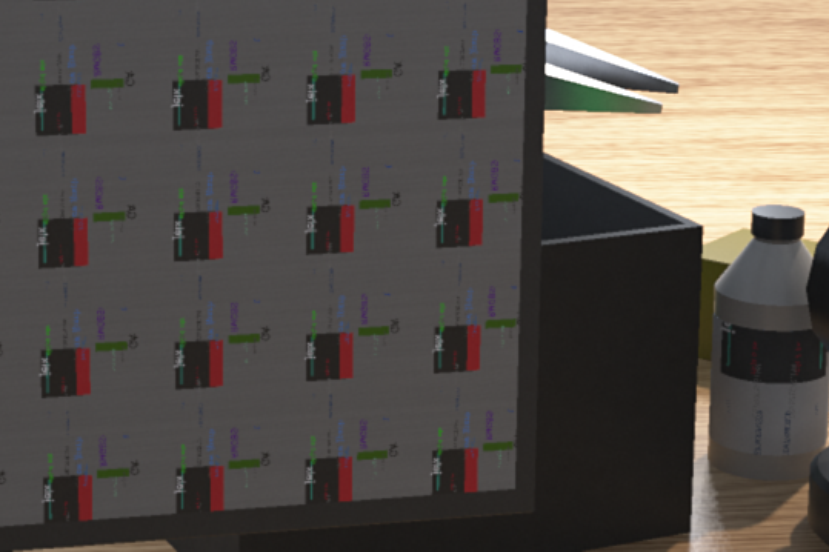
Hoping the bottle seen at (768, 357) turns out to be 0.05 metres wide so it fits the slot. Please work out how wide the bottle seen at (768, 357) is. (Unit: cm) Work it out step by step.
Distance ≈ 154.1 cm
Endpoints: (712, 340), (821, 344)
Apparent size = sqrt((821 - 712)^2 + (344 - 340)^2) = 109 px
Focal length ≈ 2750 px
Real size = distance * apparent size / focal length = 154.1 * 109 / 2750 = 6.1 cm
